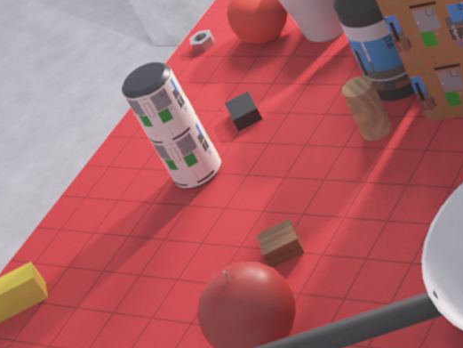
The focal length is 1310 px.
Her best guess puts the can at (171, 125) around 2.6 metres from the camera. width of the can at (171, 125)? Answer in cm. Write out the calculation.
Depth: about 132.6 cm
Endpoints: (149, 138), (194, 113)
Span in the image = sqrt((194 - 149)^2 + (138 - 113)^2) = 51 px
True span = depth * span in the image / focal length = 132.6 * 51 / 1310 = 5.2 cm
